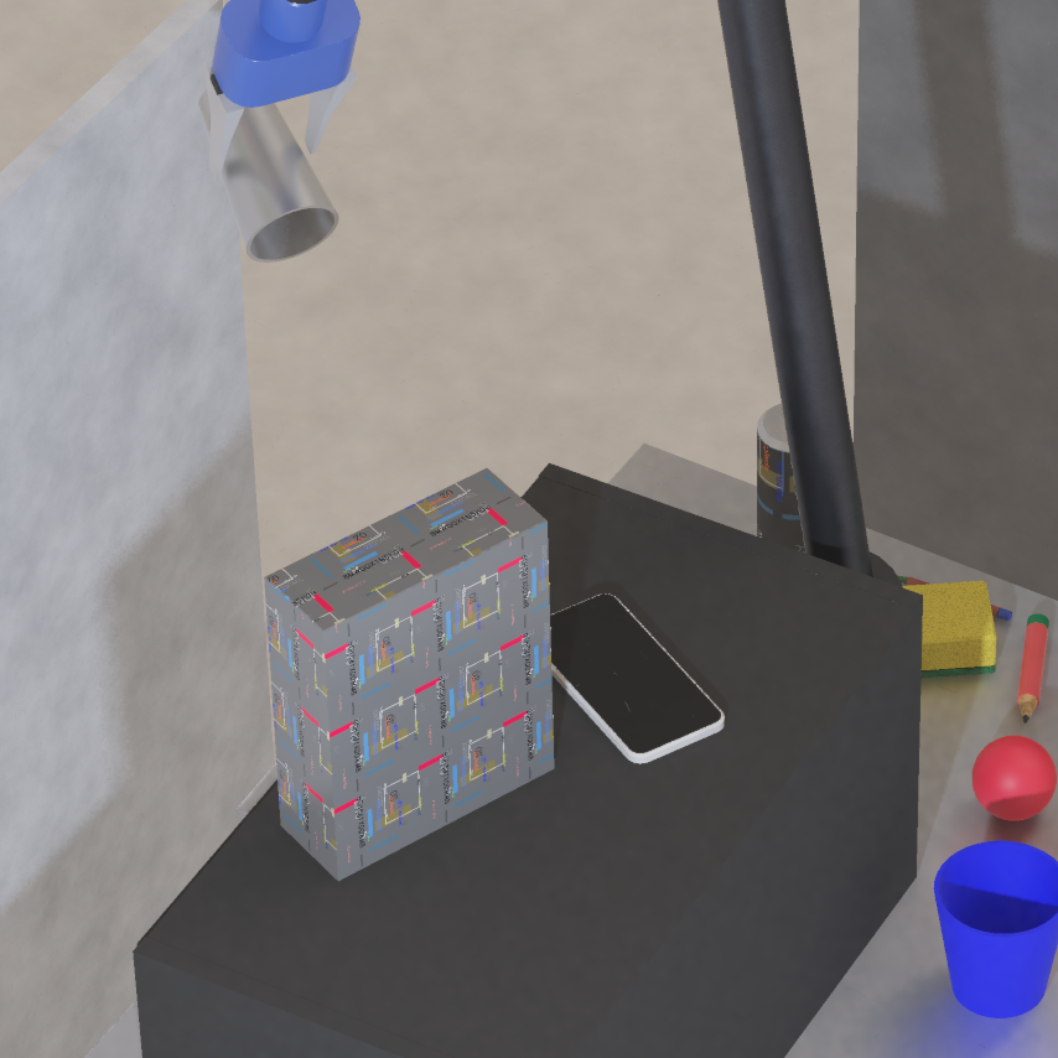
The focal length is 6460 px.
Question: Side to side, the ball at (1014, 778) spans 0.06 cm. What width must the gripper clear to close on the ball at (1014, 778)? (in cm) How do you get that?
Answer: 0.06 cm can't be right, so I'll go by the picture.
Distance from the camera ~ 428.1 cm
Edges: (971, 778), (1056, 778)
Size in the image = 1056 - 971 = 85 px
Real size = distance from the camera * size in the image / focal length = 428.1 * 85 / 6460 = 5.6 cm
